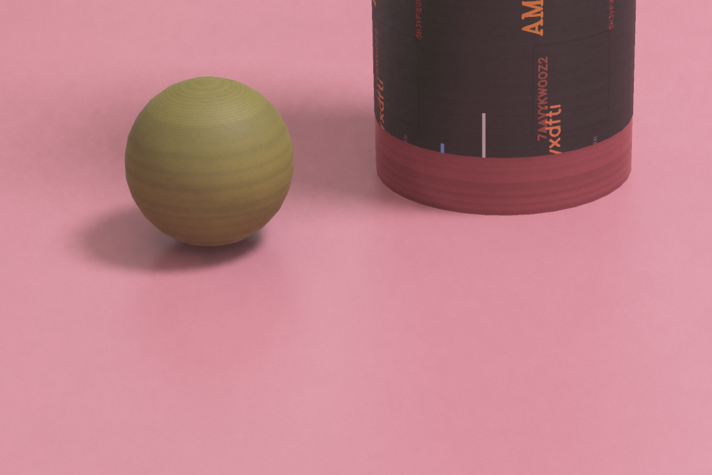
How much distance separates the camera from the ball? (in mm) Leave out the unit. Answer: 521
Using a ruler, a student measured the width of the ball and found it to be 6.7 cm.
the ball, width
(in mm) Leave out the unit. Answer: 67
